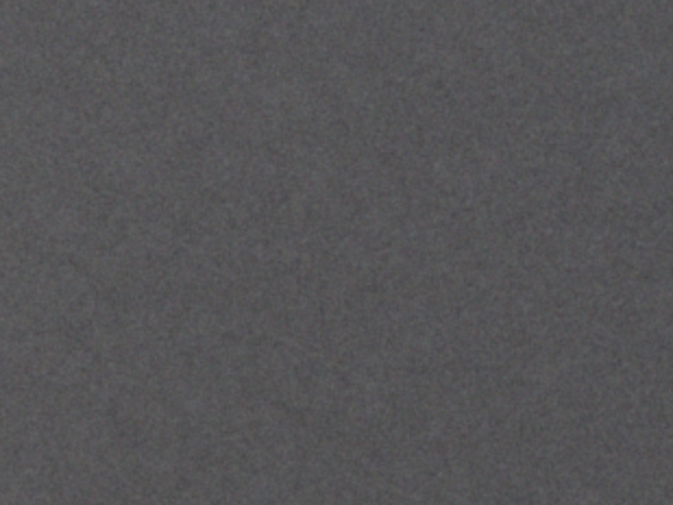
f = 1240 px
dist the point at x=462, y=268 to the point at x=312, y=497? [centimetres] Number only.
3.2
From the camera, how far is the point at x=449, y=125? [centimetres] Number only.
14.9
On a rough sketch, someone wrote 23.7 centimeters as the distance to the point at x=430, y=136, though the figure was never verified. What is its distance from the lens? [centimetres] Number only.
15
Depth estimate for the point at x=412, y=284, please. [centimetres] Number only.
14.8
